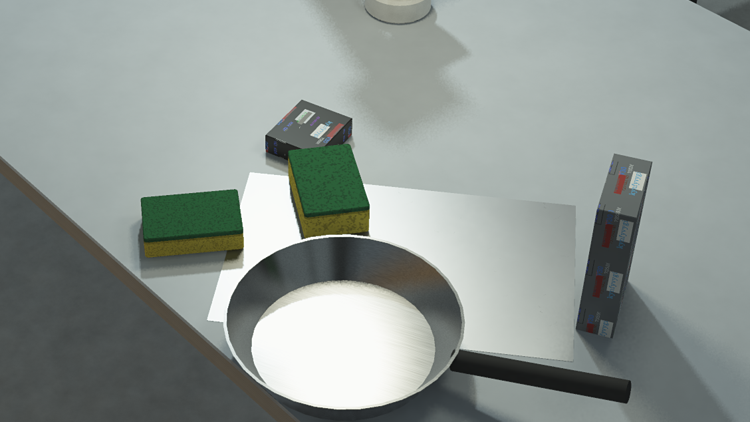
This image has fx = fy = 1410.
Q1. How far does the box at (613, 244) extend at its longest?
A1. 0.19 metres.

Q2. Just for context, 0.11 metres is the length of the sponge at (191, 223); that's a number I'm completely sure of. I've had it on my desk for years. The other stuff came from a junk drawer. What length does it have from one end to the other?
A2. 0.11 metres.

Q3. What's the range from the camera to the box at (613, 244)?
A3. 1.4 metres.

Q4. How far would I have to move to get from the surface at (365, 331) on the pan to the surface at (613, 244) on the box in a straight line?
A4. 0.27 metres.

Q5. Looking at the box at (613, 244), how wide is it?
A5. 0.04 metres.

